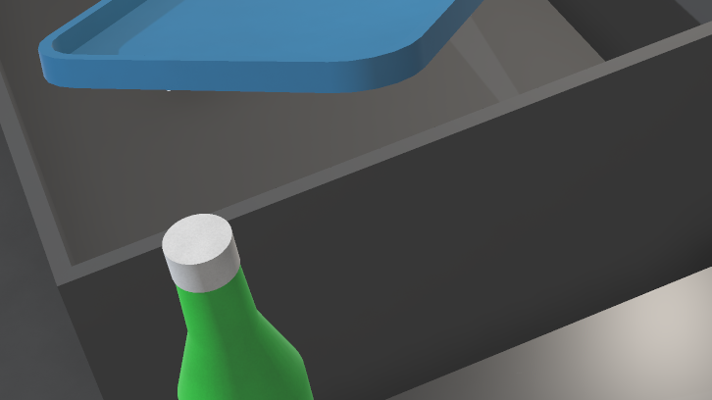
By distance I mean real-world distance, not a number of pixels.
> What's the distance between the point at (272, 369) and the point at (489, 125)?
174 mm.
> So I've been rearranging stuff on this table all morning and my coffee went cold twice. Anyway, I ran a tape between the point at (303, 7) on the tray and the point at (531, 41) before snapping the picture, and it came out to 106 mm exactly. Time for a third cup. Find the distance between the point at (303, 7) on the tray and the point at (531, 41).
106 mm.
